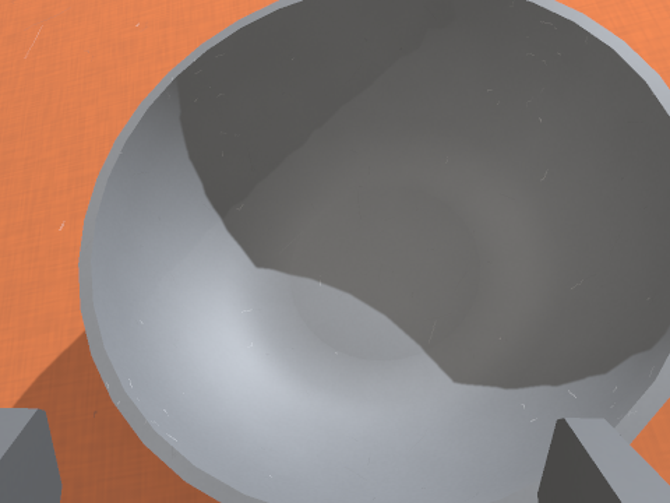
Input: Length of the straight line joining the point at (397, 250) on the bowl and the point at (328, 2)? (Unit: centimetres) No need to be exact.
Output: 7
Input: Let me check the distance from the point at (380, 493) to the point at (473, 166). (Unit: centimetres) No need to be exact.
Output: 9
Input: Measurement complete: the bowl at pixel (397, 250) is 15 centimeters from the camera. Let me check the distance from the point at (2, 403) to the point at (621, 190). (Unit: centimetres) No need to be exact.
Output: 16
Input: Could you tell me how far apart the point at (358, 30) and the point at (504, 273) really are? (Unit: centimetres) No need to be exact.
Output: 7
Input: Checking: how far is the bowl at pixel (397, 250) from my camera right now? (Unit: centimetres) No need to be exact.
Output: 15
